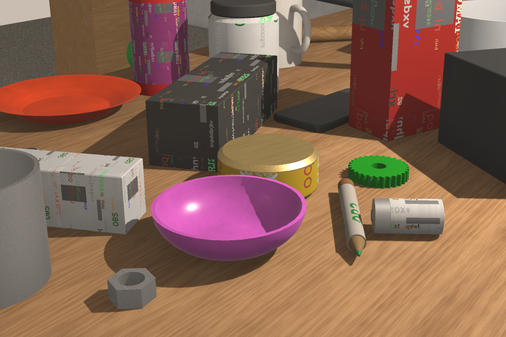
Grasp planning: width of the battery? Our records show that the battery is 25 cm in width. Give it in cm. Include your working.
25 cm can't be right, so I'll go by the picture.
Depth: about 52.5 cm
Edges: (407, 199), (407, 233)
Size in the image = 233 - 199 = 34 px
Focal length: about 720 px
Real size = depth * size in the image / focal length = 52.5 * 34 / 720 = 2.5 cm
